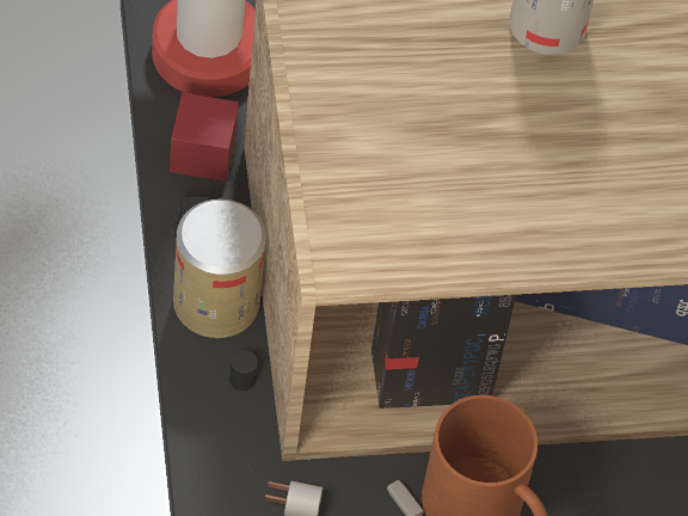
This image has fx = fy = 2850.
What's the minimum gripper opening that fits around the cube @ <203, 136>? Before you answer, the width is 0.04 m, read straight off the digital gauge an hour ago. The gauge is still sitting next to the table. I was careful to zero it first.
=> 0.04 m
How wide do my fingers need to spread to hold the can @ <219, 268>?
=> 0.05 m wide.
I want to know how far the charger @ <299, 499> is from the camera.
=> That's 1.7 m.
